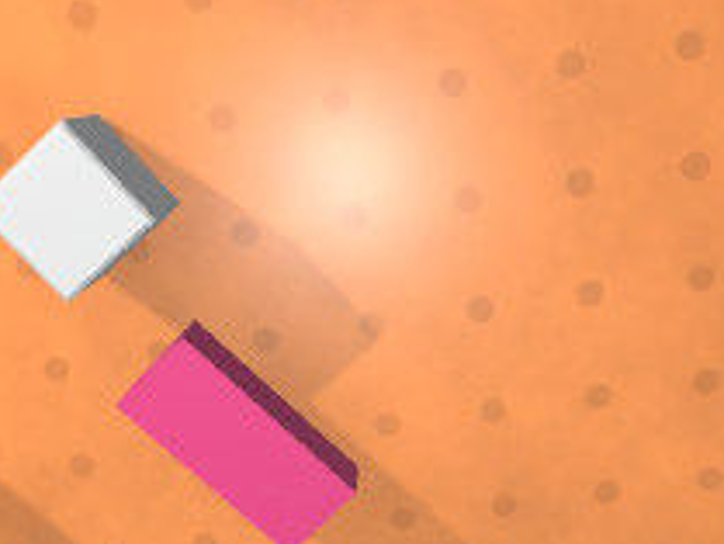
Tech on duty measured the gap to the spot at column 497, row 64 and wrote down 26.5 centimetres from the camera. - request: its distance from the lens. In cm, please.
26.5

